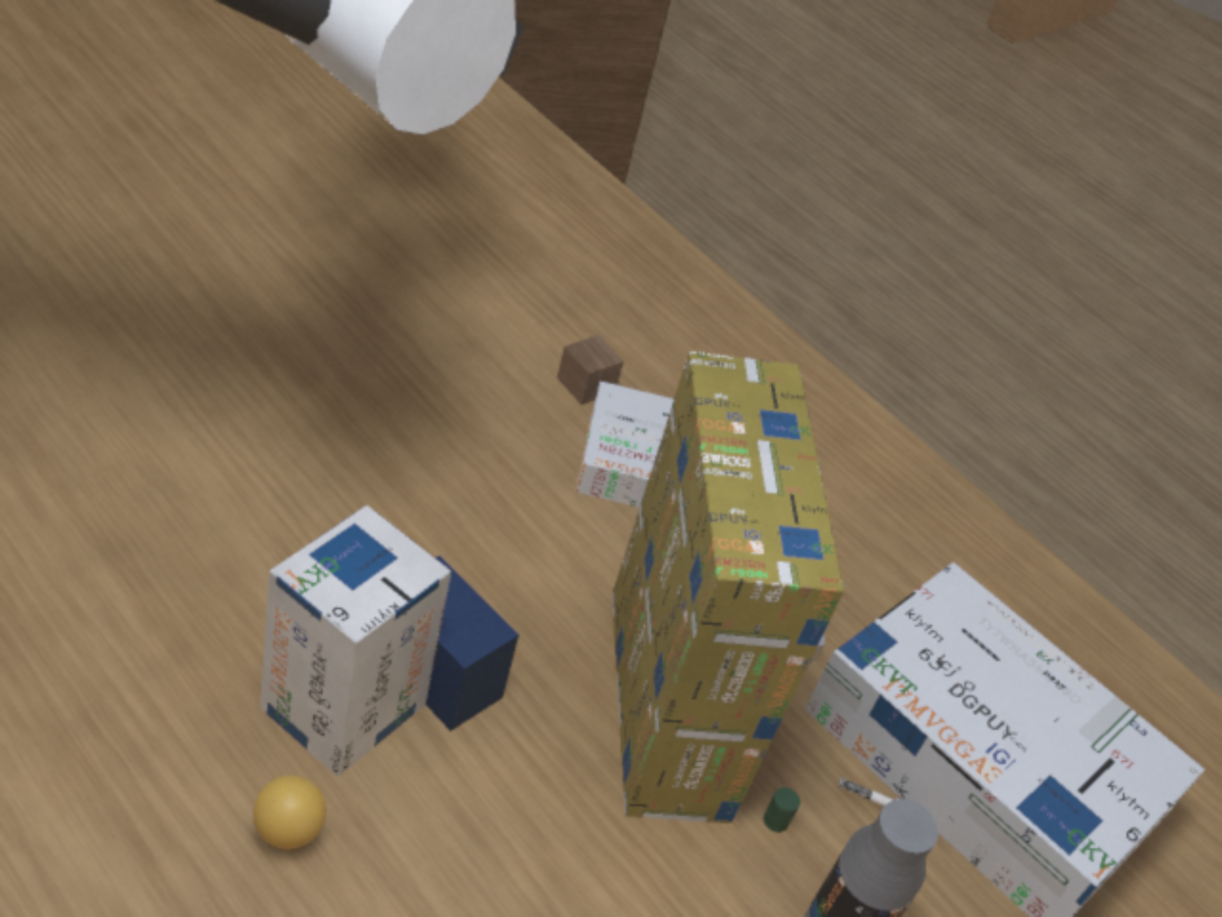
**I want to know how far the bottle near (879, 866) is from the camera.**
748 millimetres.

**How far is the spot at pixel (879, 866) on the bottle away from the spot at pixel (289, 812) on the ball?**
300 millimetres.

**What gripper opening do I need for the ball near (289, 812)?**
36 millimetres.

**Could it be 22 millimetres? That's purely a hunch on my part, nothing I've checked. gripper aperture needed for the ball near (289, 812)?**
36 millimetres.

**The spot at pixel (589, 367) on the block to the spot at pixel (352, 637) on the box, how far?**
370 millimetres.

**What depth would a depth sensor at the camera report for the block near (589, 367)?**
1063 millimetres.

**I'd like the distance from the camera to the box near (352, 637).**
745 millimetres.

